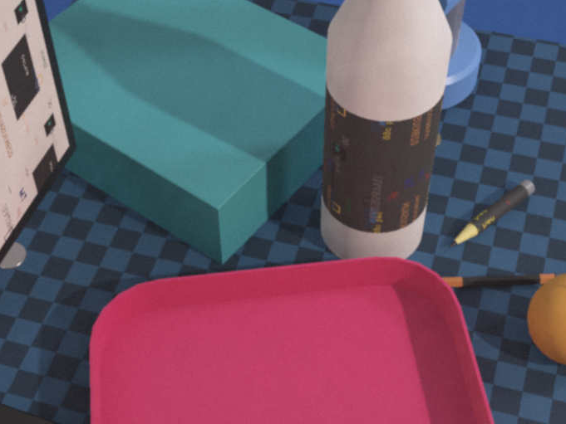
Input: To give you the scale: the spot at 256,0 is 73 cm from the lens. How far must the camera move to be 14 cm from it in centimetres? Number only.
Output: 59
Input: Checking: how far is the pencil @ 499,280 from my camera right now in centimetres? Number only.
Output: 56.9
